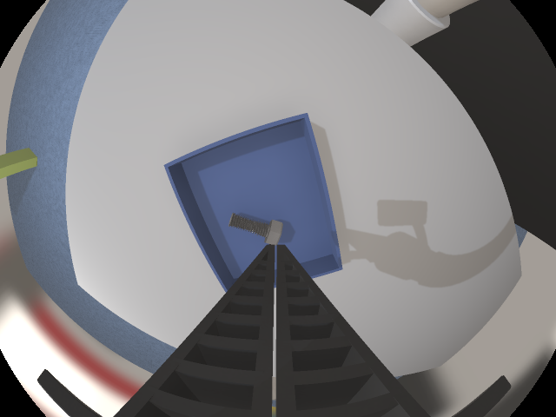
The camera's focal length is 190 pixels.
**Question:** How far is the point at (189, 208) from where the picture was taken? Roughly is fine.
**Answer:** roughly 0.19 metres

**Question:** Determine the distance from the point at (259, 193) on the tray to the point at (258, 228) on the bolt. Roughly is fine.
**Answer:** roughly 0.04 metres

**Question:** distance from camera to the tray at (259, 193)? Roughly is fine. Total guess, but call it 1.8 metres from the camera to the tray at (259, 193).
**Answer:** roughly 0.2 metres

